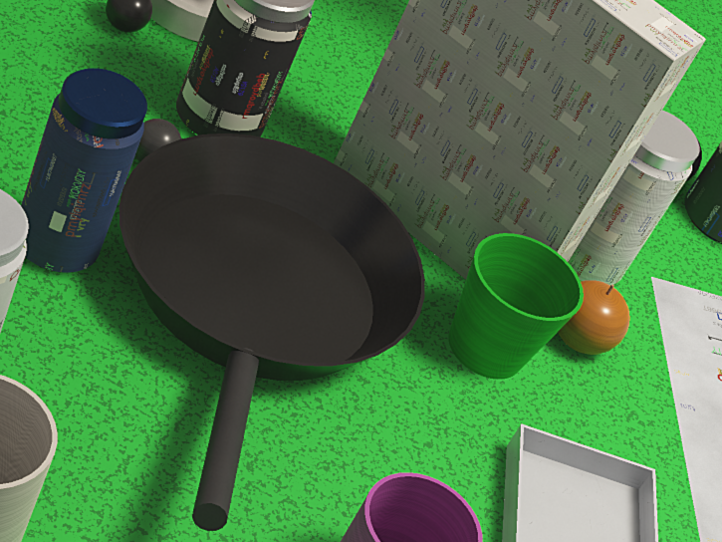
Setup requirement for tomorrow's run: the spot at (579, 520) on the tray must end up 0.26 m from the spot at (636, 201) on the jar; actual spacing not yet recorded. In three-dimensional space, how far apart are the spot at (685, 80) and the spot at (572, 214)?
About 0.5 m apart.
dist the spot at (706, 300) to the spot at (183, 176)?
Looks like 0.48 m.
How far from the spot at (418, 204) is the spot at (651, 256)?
roughly 0.24 m
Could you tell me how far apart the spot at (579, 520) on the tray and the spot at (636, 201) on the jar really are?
I get 0.28 m.
